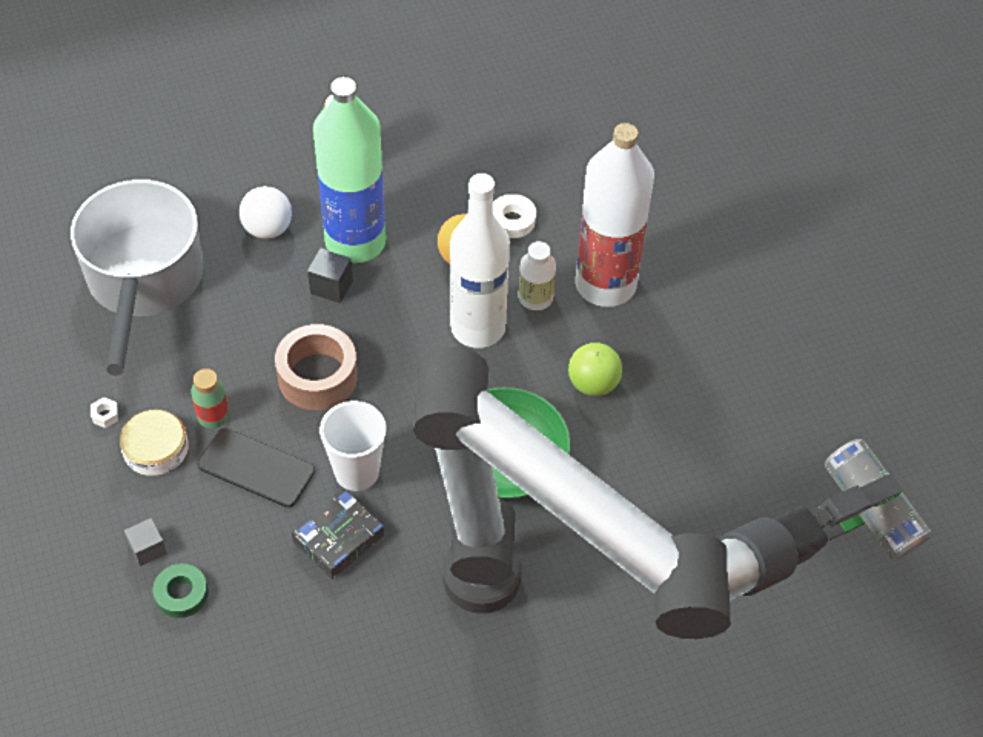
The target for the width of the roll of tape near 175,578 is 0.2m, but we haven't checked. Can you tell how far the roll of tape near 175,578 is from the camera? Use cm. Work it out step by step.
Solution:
Physical size: about 6.4 cm
Opposite edges: (154, 591), (206, 591)
Size in the image = 206 - 154 = 52 px
Focal length: about 1580 px
Distance = focal length * physical size / size in the image = 1580 * 6.4 / 52 = 194.5 cm
